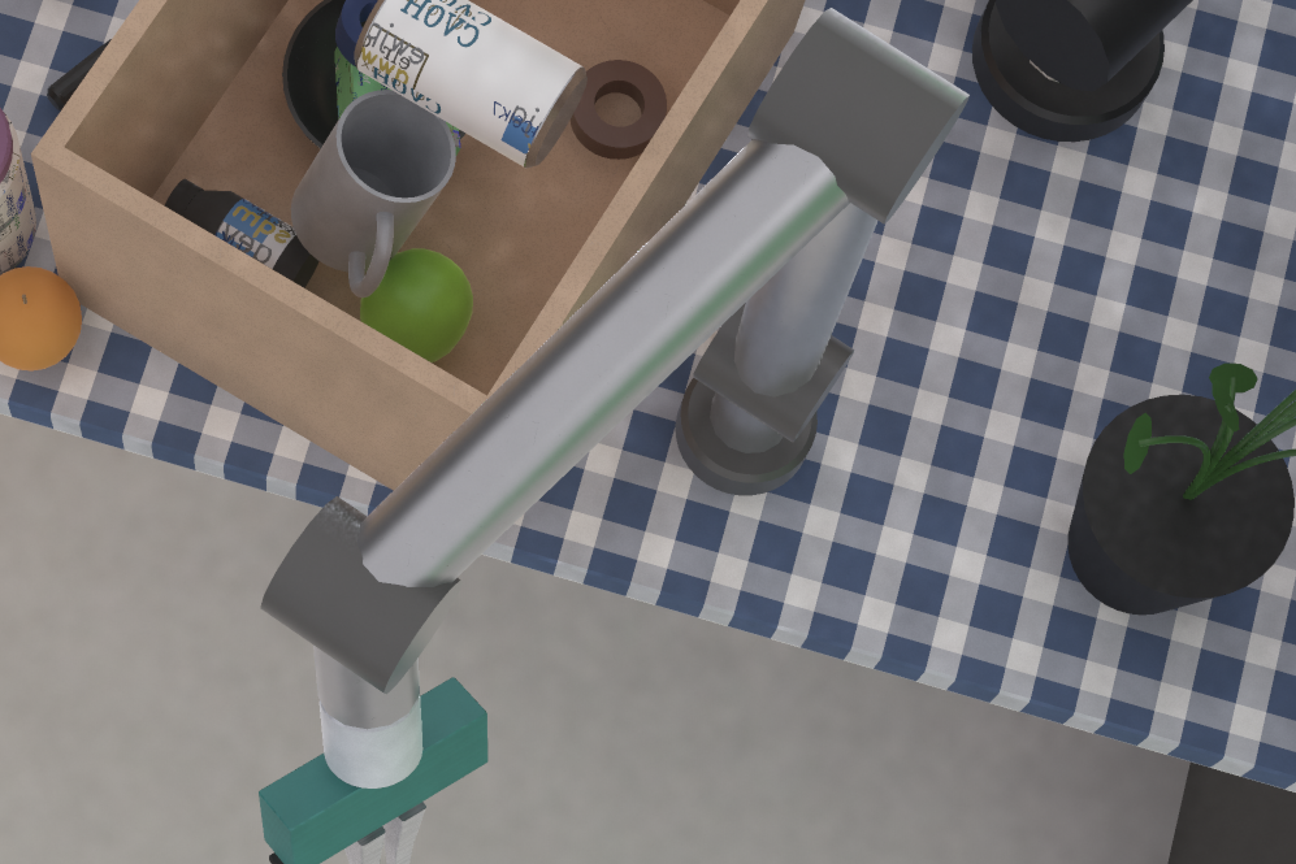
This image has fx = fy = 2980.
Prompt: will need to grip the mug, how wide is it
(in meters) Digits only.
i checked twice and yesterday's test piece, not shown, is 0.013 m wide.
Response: 0.07

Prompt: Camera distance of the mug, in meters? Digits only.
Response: 1.8

